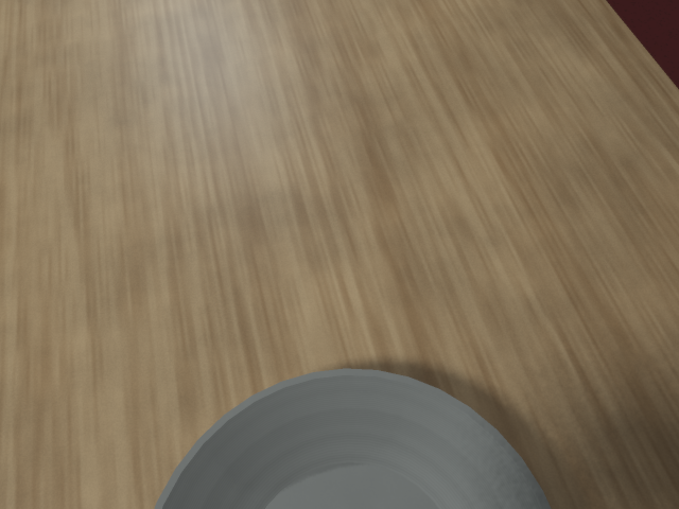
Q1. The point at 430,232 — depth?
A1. 31.8cm.

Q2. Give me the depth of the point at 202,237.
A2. 32.3cm.

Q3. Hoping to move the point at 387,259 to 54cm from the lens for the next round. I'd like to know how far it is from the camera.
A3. 31.1cm.

